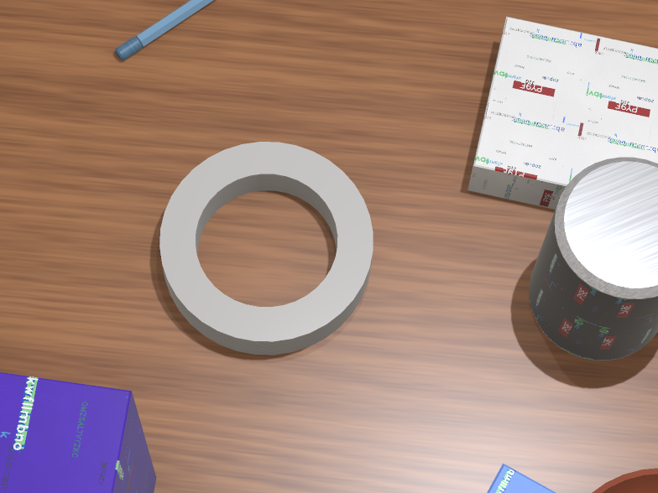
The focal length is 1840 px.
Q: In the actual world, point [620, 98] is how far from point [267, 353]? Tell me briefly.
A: About 9.3 inches apart.
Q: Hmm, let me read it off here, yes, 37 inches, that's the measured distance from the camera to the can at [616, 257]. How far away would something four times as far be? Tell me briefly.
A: Going by the figure you gave, it's 148 inches.
